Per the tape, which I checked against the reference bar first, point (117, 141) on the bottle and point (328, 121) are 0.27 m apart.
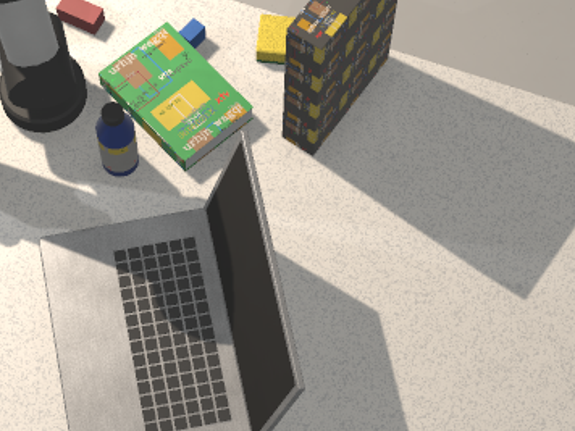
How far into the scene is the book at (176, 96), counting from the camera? About 2.01 m.
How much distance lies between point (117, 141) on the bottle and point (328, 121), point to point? 0.27 m.
